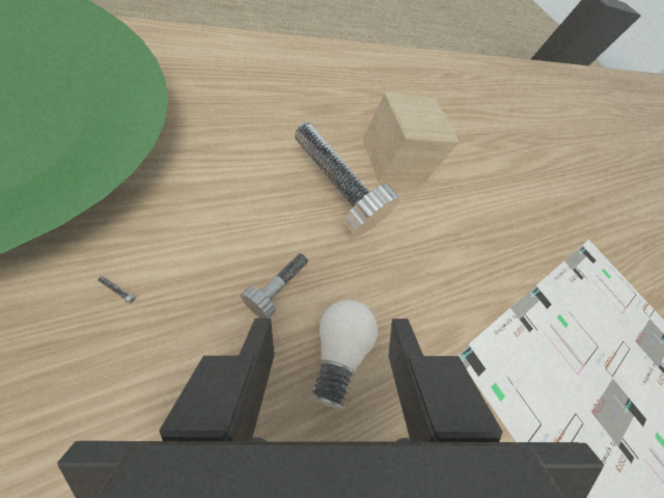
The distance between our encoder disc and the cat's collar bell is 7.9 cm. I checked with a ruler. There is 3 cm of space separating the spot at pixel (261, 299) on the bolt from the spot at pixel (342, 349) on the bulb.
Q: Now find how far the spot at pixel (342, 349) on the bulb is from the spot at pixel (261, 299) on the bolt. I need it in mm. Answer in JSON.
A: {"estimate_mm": 30}
